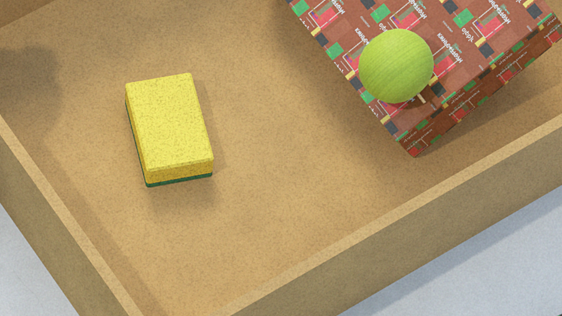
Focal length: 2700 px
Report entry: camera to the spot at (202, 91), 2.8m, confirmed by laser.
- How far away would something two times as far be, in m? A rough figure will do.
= 5.6
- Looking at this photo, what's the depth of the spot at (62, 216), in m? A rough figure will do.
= 2.6
